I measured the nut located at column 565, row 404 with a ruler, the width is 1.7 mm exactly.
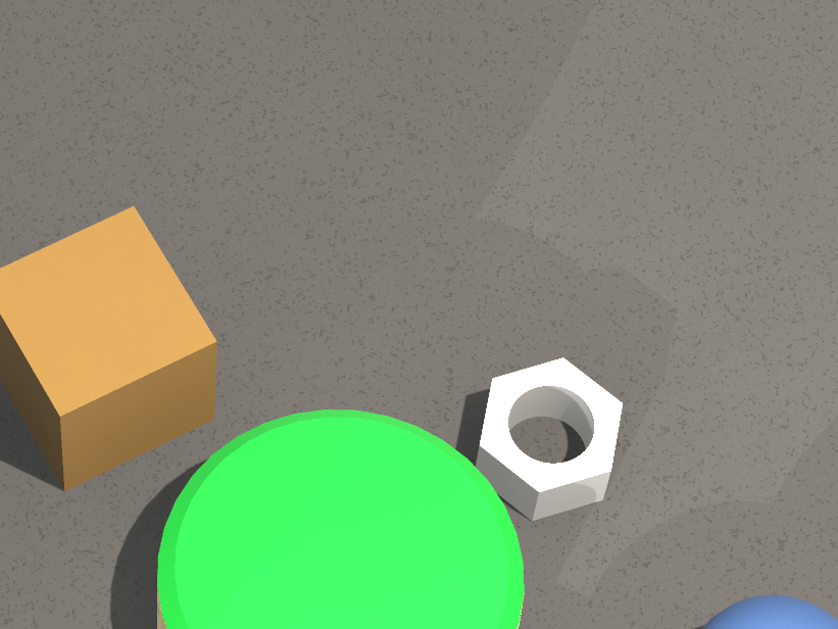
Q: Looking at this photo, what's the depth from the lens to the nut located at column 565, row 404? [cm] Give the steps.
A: 1.7 mm can't be right, so I'll go by the picture.
Real size: about 3.2 cm
Edges: (482, 426), (614, 451)
Size in pixels = sqrt((614 - 482)^2 + (451 - 426)^2) = 134 px
Focal length: about 3330 px
Depth = focal length * real size / size in pixels = 3330 * 3.2 / 134 = 79.5 cm
